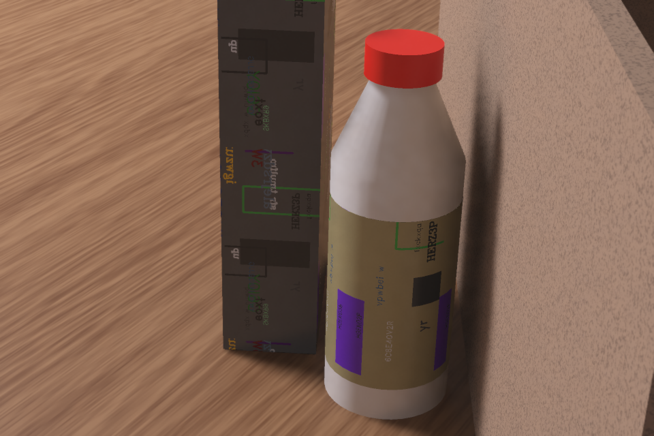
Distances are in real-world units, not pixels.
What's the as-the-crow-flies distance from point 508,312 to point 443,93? approx. 34.9 centimetres
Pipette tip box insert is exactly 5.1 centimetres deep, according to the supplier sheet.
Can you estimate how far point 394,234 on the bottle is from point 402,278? approx. 2 centimetres
